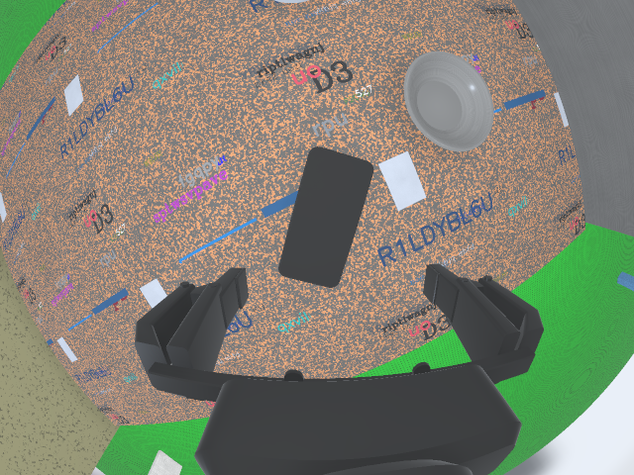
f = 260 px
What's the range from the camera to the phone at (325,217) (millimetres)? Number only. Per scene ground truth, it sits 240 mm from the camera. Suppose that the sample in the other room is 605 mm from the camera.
240
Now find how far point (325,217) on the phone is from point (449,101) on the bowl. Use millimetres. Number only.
179
